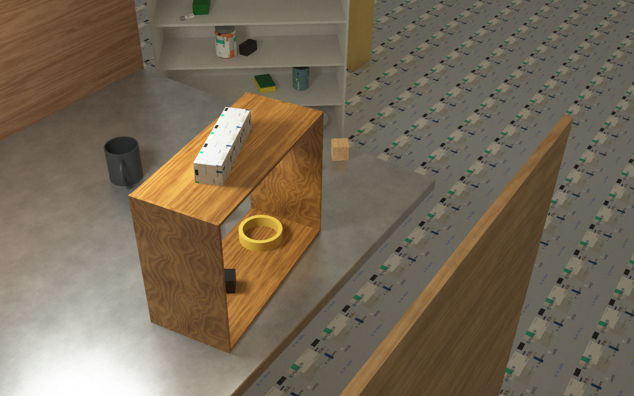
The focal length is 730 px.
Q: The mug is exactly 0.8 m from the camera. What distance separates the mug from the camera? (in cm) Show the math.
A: Depth = 80.0 cm (your figure)
There's nothing to calculate: the depth is 80.0 cm.
